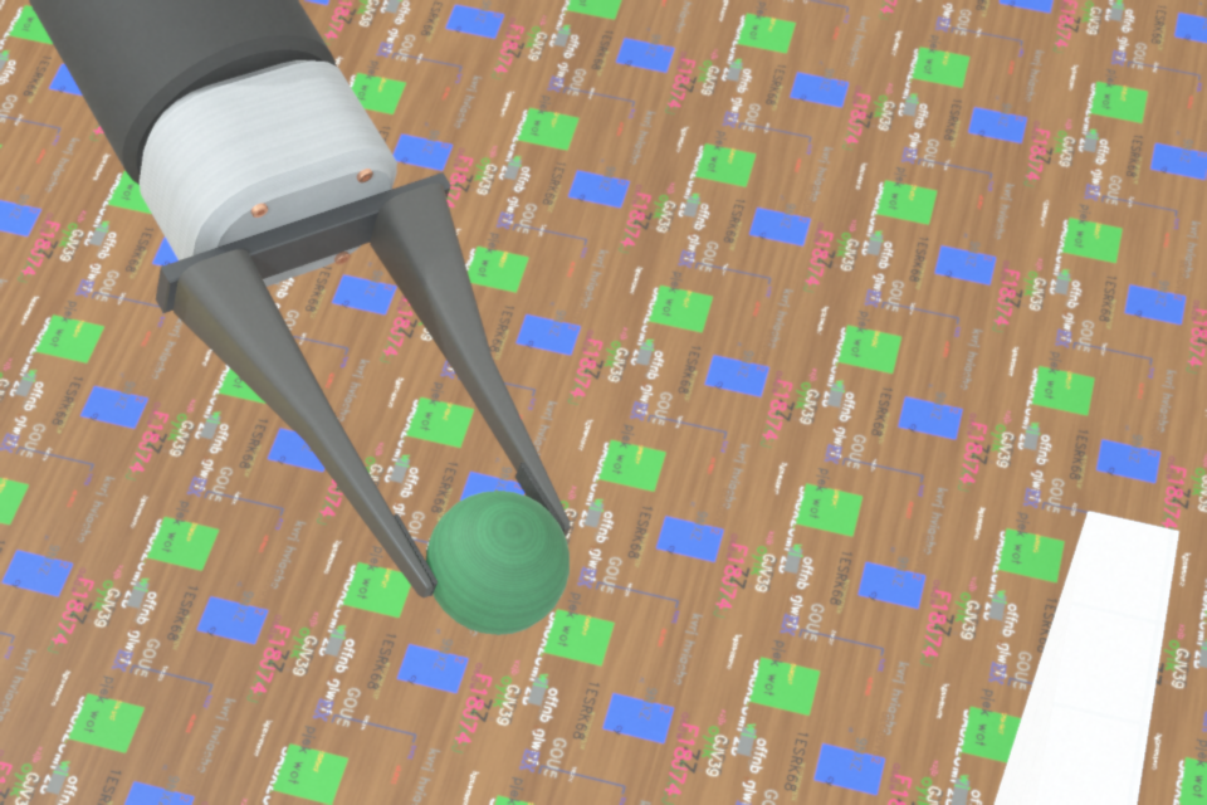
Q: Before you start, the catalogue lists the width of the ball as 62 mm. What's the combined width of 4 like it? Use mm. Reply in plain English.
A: That comes to 248 mm.
